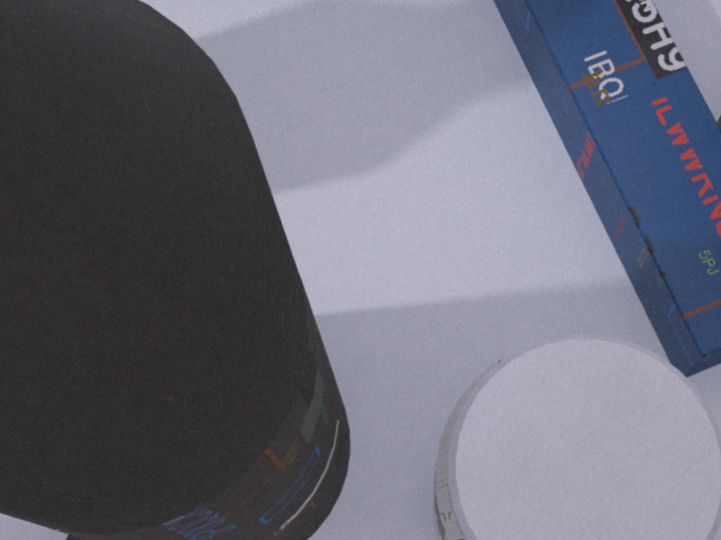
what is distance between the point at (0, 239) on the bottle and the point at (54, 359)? About 0.9 inches
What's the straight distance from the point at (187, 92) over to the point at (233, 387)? About 2 inches
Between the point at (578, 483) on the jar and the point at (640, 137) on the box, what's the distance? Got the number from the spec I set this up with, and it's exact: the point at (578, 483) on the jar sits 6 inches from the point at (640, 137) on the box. 6 inches
